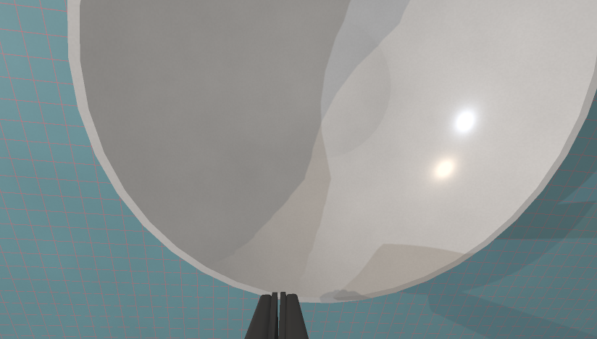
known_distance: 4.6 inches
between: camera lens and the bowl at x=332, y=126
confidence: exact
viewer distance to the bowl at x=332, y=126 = 4.6 inches
